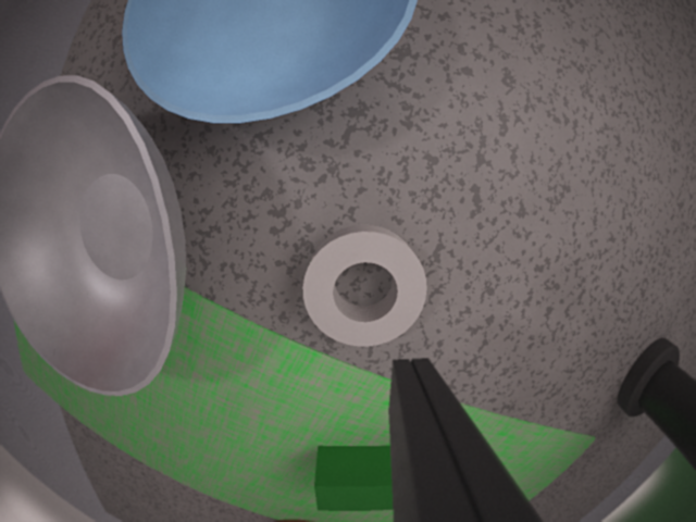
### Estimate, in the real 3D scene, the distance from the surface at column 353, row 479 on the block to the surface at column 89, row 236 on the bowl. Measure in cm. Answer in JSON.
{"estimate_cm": 24.4}

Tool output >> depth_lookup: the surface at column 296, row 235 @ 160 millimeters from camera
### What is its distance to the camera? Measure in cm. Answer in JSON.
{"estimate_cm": 16}

